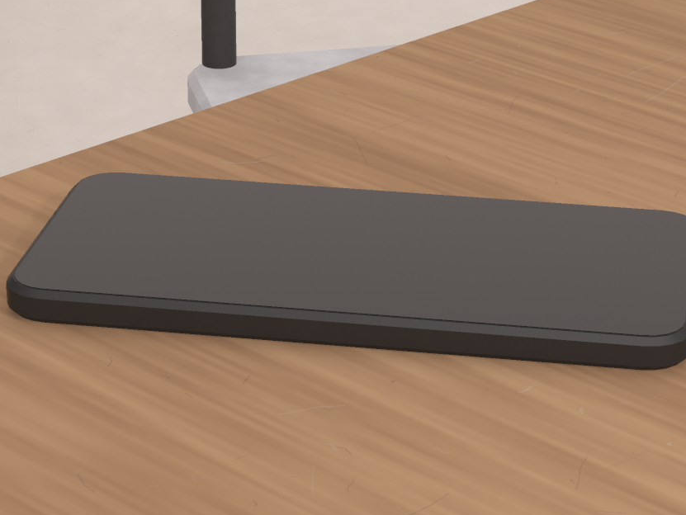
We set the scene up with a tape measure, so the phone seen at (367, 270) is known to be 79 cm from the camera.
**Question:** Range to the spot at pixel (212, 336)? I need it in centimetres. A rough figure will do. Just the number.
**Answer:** 77

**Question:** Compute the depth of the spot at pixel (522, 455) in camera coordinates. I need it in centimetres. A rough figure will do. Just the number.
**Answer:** 70

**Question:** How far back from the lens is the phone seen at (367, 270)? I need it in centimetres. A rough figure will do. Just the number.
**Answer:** 79

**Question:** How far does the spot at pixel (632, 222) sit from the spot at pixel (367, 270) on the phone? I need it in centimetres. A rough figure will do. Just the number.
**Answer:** 10

